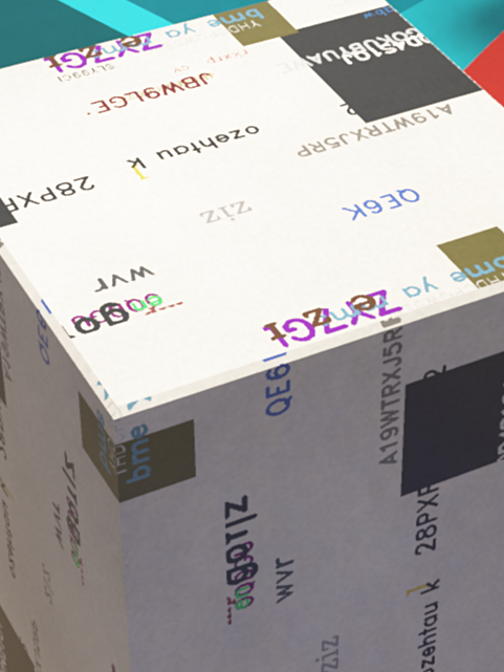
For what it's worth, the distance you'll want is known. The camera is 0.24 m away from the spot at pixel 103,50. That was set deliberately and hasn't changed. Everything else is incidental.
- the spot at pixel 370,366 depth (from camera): 0.2 m
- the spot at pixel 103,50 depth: 0.24 m
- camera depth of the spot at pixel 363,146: 0.22 m
